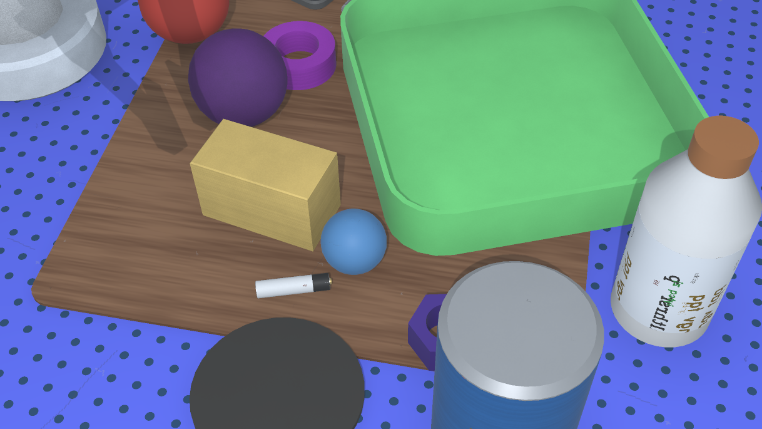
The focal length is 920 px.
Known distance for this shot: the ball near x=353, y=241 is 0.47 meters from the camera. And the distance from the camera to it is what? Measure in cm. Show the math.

Distance from the camera ~ 47.0 cm (from the question)
Answer: 47.0 cm
